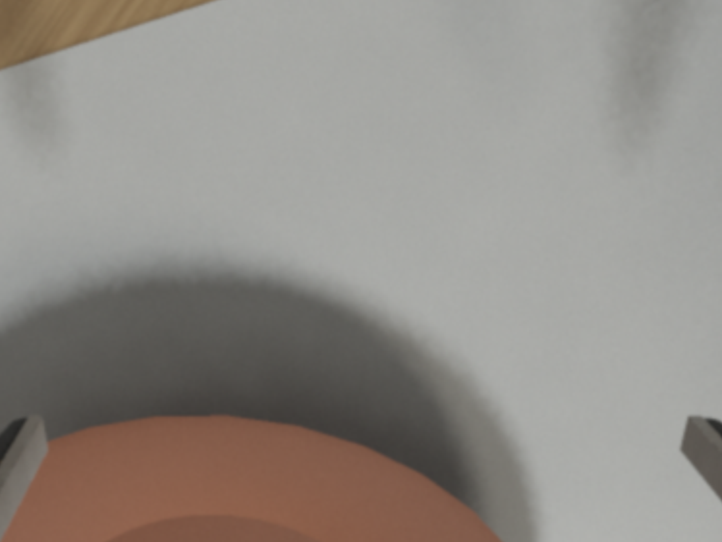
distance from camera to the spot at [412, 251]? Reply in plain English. Relative to the camera, the spot at [412, 251] sits at a depth of 13.1 cm.
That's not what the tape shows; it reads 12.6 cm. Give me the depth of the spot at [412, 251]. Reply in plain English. The spot at [412, 251] has a depth from the camera of 12.6 cm.
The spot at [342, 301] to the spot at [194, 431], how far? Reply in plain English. Straight-line distance, the spot at [342, 301] to the spot at [194, 431]: 3.6 cm.
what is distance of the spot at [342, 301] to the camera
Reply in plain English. Seen from the camera, the spot at [342, 301] lies at a depth of 12.8 cm.
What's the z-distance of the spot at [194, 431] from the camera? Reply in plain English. The z-distance from the camera to the spot at [194, 431] is 11.8 cm.
